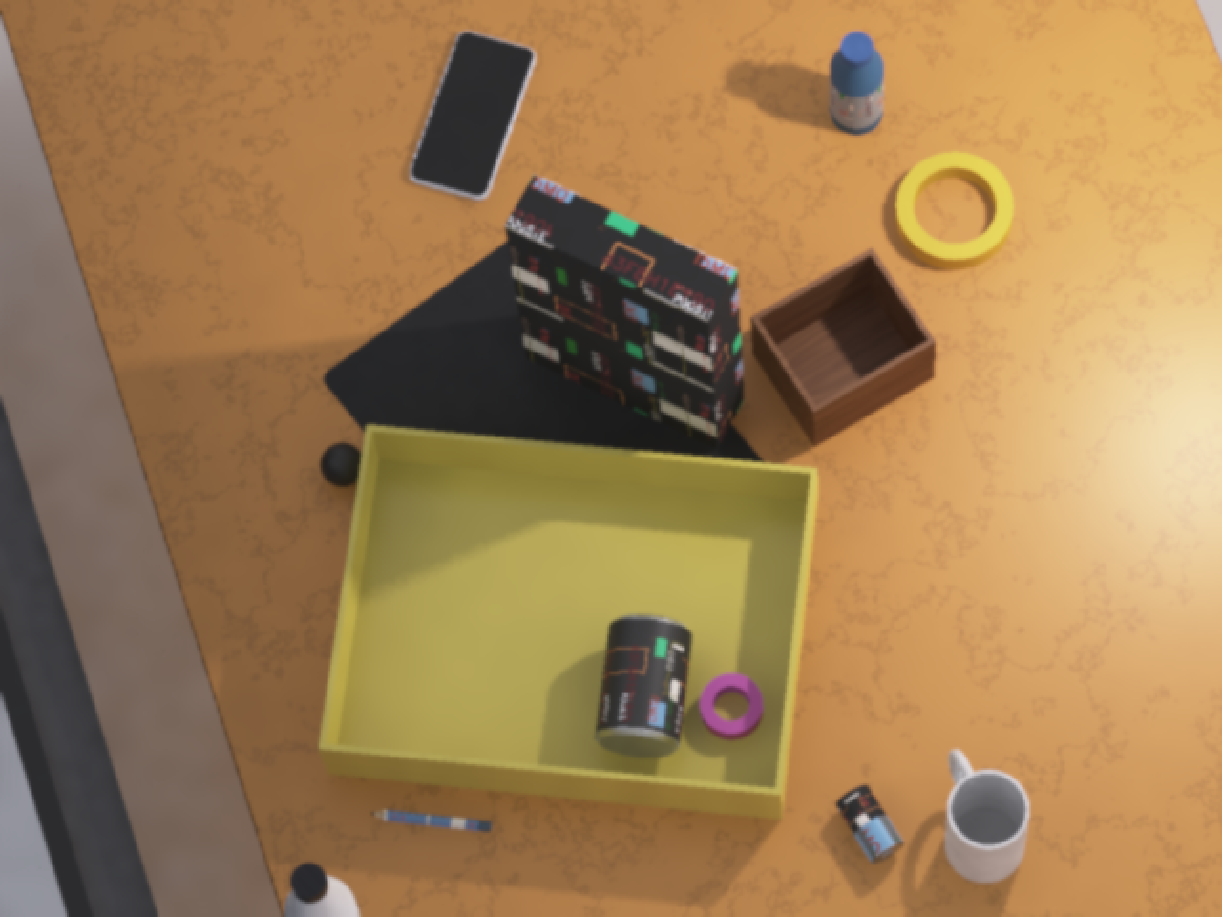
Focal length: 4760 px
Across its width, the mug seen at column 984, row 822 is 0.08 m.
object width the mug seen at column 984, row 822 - 0.08 m
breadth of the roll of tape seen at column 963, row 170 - 0.12 m
